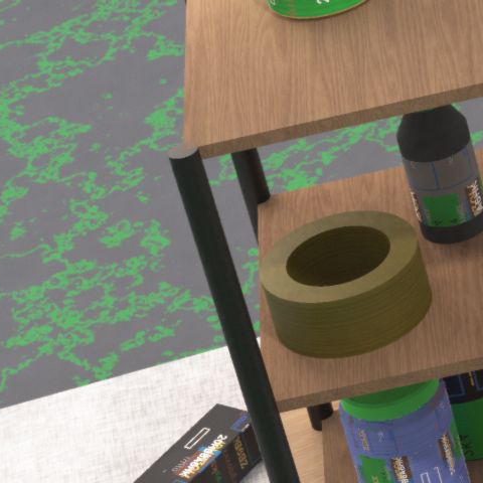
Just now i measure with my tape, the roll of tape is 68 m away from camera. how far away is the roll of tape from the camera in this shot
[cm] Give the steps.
68 m can't be right, so I'll go by the picture.
Physical size ≈ 11.2 cm
Endpoints: (269, 306), (423, 262)
Size in pixels = √((423 - 269)² + (306 - 262)²) = 160 px
Focal length ≈ 2950 px
Distance = focal length × physical size / size in pixels = 2950 × 11.2 / 160 = 206.5 cm
